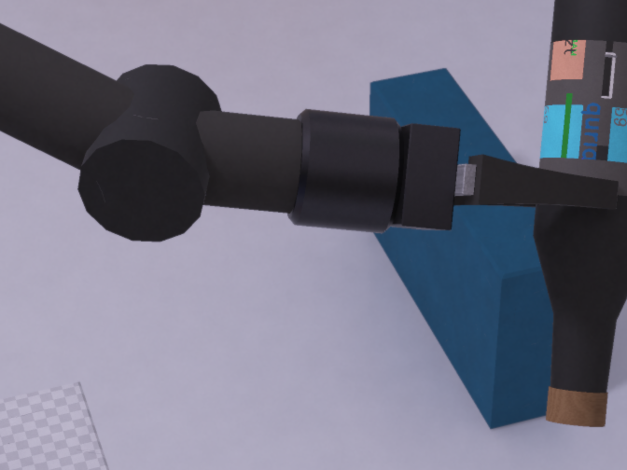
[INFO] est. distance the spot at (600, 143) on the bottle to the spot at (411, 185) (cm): 9.8
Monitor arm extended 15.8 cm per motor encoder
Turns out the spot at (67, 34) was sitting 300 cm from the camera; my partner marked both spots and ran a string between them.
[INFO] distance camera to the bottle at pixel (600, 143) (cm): 82.6
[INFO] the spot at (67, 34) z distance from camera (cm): 300
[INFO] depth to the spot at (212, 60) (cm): 292.7
